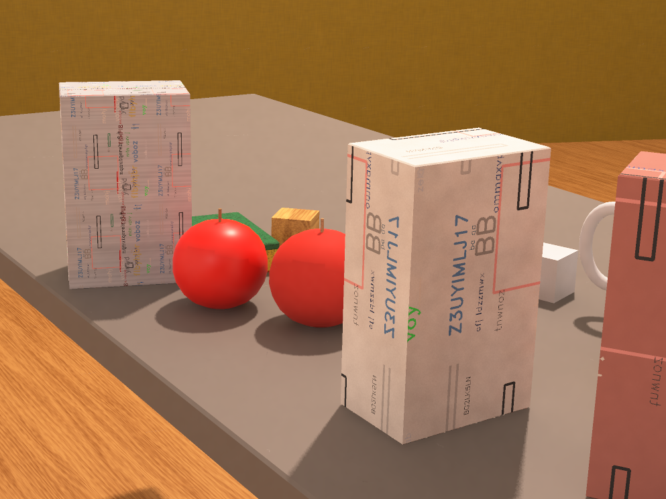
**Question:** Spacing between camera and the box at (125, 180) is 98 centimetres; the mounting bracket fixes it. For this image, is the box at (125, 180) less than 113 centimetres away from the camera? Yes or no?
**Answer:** Yes.

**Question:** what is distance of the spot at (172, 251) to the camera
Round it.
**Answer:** 101 centimetres.

